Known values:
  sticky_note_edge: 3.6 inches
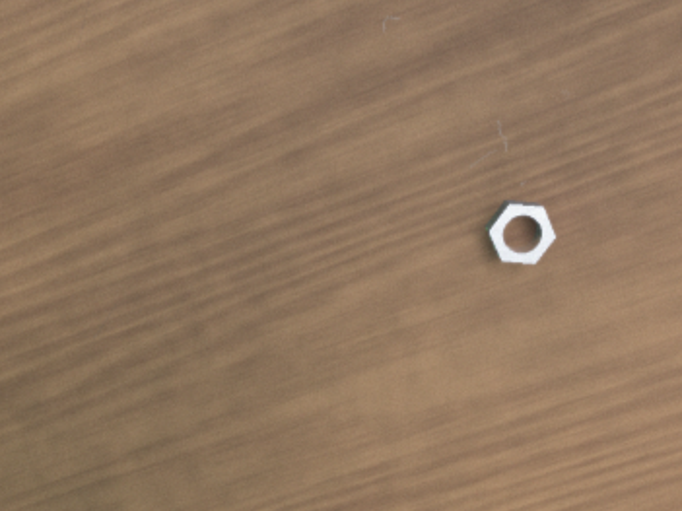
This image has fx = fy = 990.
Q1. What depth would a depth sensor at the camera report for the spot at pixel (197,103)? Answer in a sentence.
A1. I'd estimate 11 inches.

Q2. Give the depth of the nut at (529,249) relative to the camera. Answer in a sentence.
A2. The depth is 11.1 inches.

